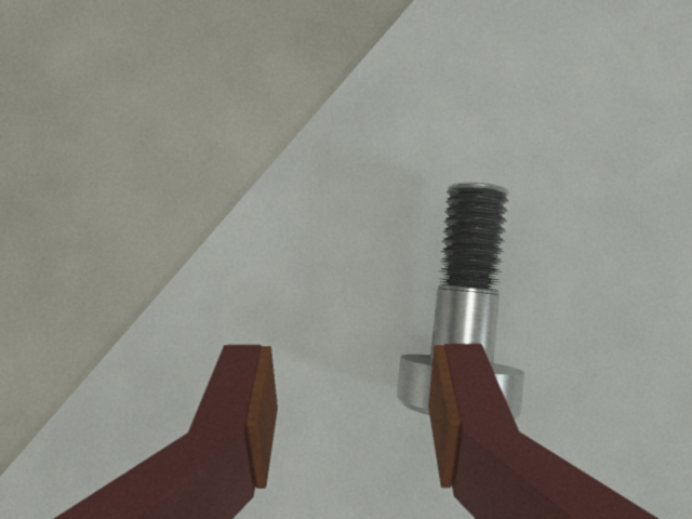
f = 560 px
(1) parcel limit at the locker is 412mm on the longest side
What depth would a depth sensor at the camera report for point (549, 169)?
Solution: 198mm.
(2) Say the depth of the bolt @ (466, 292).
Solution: 167mm.
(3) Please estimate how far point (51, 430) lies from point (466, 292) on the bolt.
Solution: 147mm.
